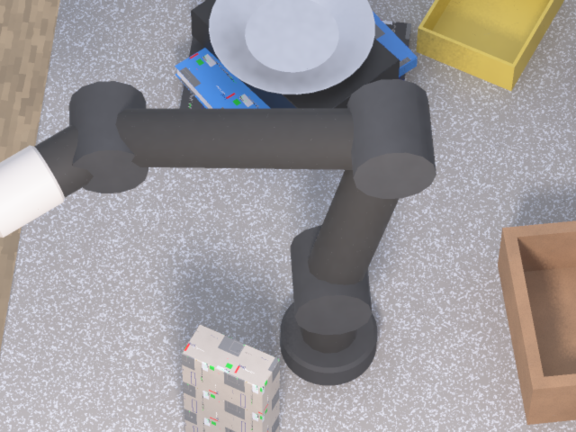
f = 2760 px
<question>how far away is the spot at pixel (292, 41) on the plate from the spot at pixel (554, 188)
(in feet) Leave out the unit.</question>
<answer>1.1</answer>
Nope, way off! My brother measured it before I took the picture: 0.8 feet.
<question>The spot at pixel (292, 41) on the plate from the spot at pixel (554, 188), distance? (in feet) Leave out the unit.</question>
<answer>0.8</answer>
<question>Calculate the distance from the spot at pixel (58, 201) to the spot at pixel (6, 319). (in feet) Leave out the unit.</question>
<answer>0.6</answer>
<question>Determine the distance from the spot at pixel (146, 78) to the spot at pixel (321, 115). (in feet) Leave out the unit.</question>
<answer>1.3</answer>
